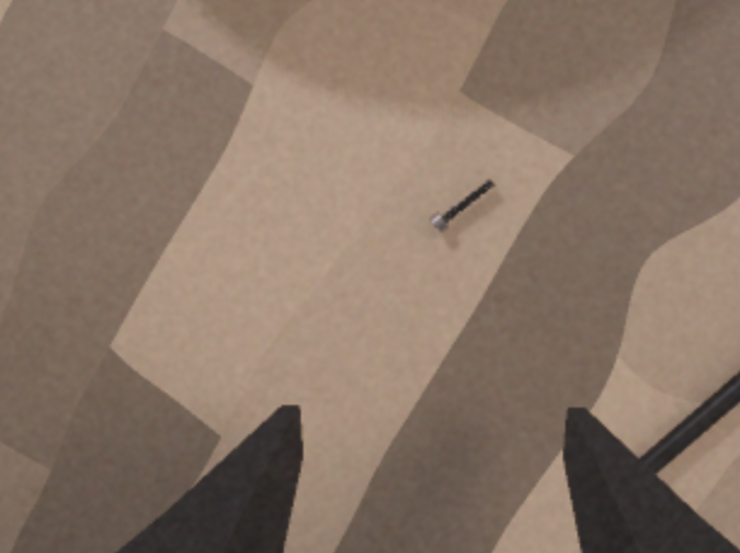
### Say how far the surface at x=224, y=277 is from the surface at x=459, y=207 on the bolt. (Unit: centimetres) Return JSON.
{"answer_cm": 7}

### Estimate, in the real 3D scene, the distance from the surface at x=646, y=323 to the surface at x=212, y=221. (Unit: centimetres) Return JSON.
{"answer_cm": 12.2}

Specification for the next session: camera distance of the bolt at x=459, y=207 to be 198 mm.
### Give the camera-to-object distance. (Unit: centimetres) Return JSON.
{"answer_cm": 18.3}

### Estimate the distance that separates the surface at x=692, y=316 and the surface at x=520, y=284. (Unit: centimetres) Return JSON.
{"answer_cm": 4.5}

